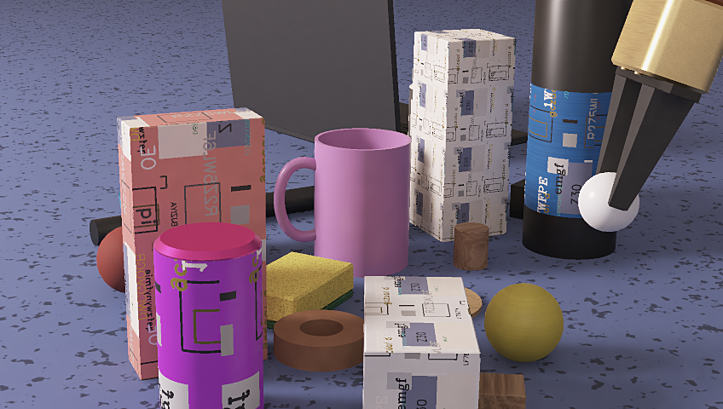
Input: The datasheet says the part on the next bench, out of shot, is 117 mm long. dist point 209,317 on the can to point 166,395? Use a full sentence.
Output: The segment joining point 209,317 on the can and point 166,395 has a length of 65 mm.
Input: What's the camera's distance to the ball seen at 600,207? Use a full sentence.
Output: The ball seen at 600,207 sits 732 mm from the camera.
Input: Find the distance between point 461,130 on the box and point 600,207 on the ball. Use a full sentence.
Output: As the crow flies, point 461,130 on the box to point 600,207 on the ball is 328 mm.
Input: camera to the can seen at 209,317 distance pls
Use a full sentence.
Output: Relative to the camera, the can seen at 209,317 sits at a depth of 670 mm.
